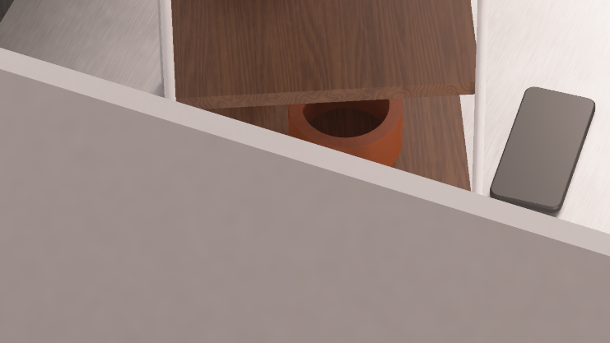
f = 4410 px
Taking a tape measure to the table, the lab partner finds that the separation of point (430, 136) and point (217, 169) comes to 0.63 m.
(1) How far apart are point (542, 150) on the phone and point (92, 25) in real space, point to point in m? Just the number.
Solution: 0.58
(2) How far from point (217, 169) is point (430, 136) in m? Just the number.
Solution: 0.63
